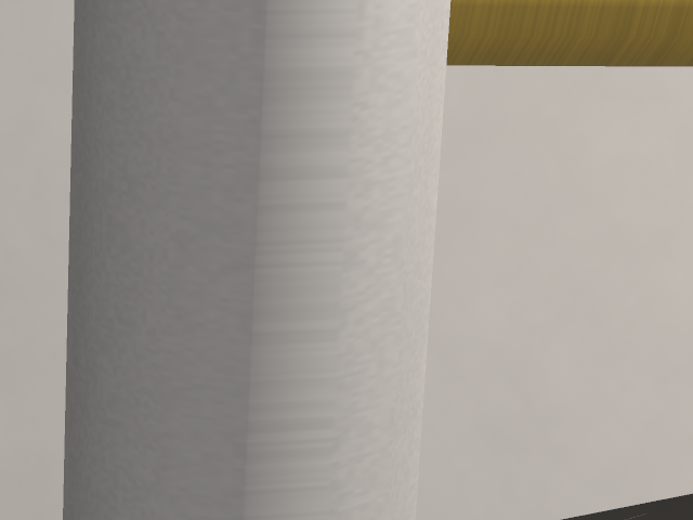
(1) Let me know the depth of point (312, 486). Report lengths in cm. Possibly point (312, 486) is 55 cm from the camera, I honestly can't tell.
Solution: Its depth is about 46.3 cm.
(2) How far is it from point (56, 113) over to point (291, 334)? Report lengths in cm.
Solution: I'd say 218.7 cm.
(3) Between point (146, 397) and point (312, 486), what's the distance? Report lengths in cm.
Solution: Roughly 3.1 cm in a straight line.
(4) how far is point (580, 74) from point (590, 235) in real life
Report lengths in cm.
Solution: I'd say 14.4 cm.
